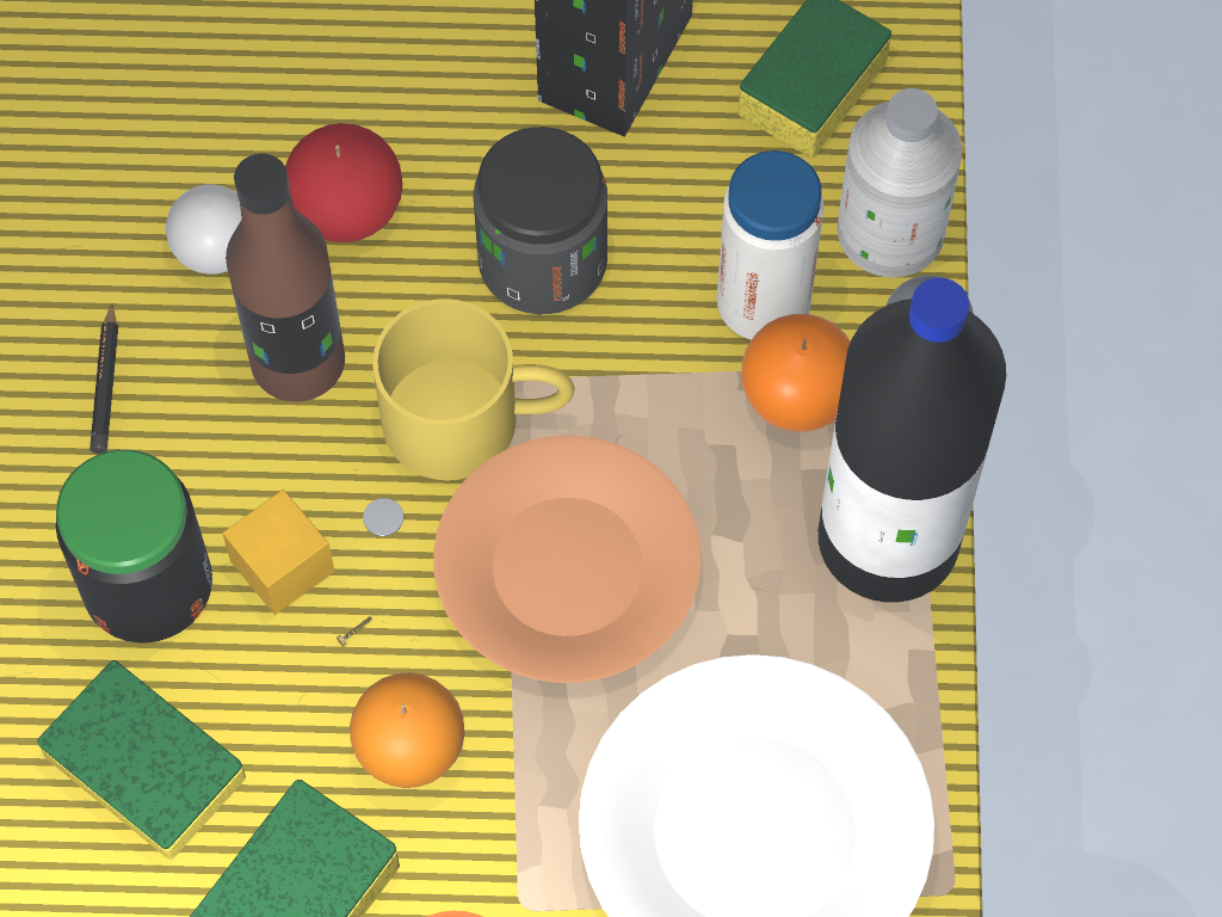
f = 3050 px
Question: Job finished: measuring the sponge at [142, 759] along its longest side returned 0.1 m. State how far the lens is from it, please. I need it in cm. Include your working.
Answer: Physical span = 10.0 cm (from the question)
Edge pixels: (73, 701), (211, 815)
Span in pixels = √((211 - 73)² + (815 - 701)²) = 179 px
Distance = focal length · physical span / span in pixels = 3050 · 10.0 / 179 = 170.4 cm
